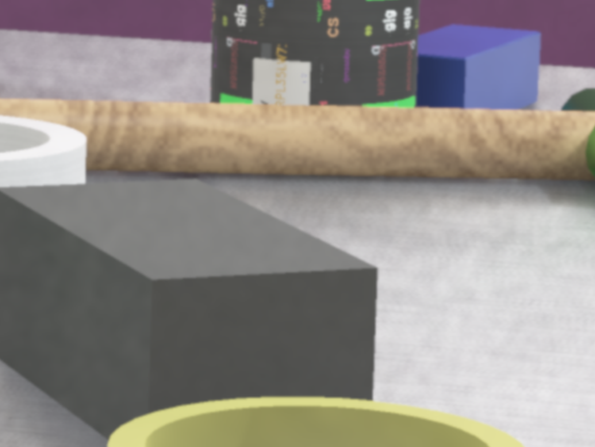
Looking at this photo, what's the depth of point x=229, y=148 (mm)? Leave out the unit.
1176
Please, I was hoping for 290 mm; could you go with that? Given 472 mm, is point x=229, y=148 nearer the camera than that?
no
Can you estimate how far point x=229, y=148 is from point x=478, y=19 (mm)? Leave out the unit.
3735
